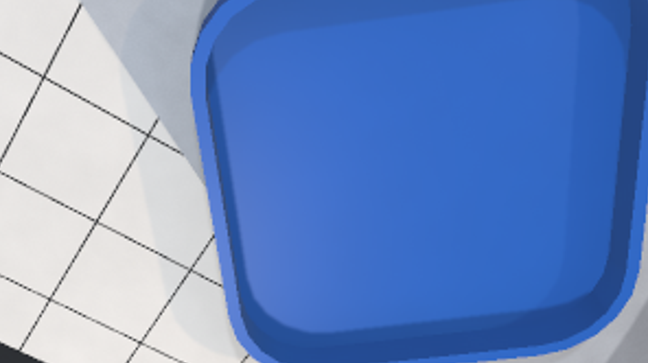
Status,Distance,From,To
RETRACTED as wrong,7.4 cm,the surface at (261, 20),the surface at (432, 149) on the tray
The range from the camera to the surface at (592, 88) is 37.1 cm.
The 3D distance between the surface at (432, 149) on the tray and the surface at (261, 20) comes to 10.5 cm.
